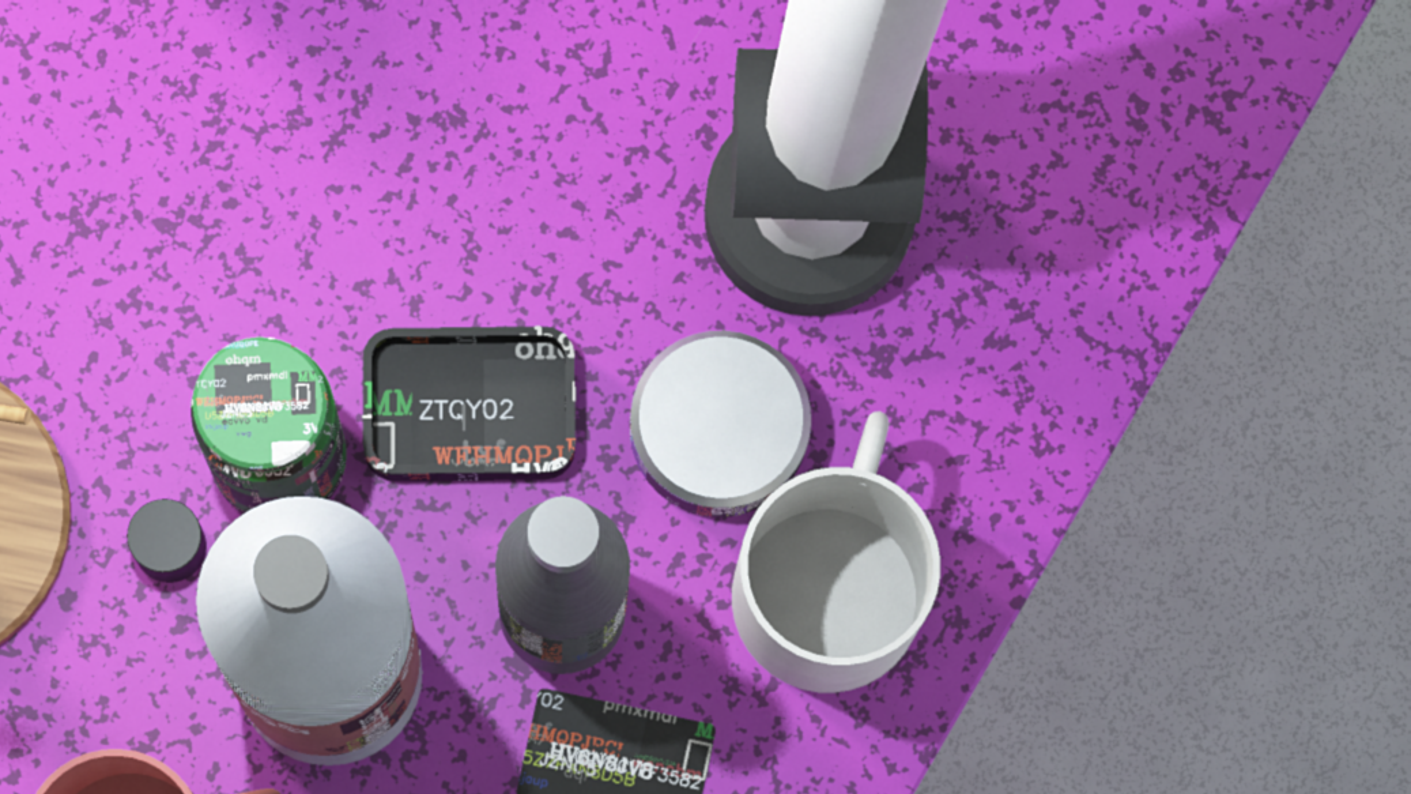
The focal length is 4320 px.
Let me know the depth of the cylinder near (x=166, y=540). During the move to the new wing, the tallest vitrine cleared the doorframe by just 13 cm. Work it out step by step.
Actual size ≈ 3.4 cm
Endpoints: (133, 557), (199, 524)
Apparent size = √((199 − 133)² + (557 − 524)²) = 74 px
Distance from the camera = focal length × actual size ÷ apparent size = 4320 × 3.4 ÷ 74 = 198.5 cm
